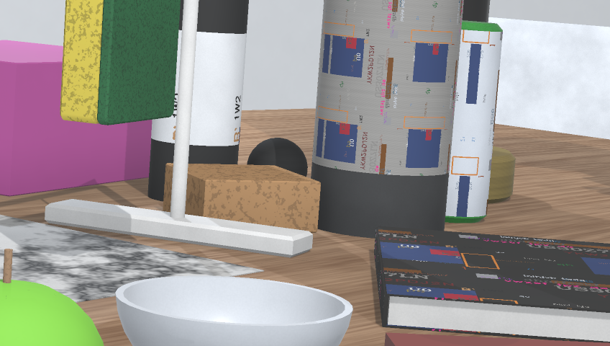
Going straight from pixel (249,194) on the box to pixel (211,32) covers 14 centimeters.
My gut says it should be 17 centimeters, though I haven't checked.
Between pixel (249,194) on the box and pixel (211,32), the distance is 14 centimeters.
